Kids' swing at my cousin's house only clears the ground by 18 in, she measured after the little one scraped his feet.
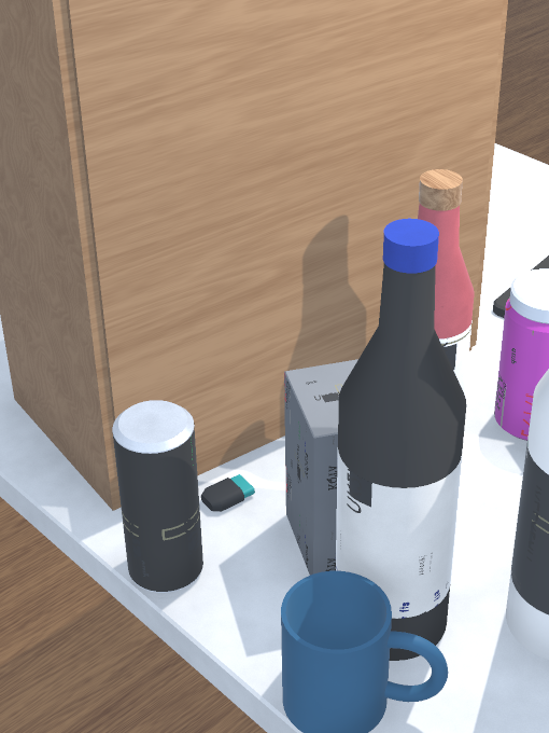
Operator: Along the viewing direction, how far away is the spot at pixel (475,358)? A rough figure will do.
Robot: 43 in.
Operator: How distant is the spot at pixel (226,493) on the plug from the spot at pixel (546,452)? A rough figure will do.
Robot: 11 in.
